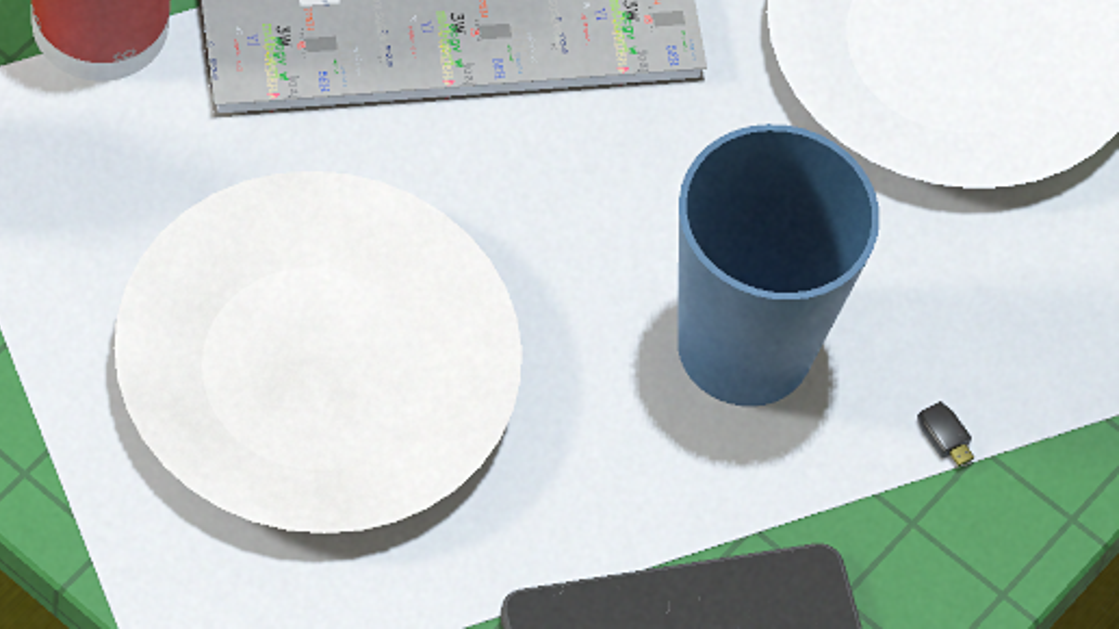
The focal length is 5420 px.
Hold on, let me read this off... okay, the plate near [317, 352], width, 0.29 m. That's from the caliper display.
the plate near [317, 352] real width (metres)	0.29
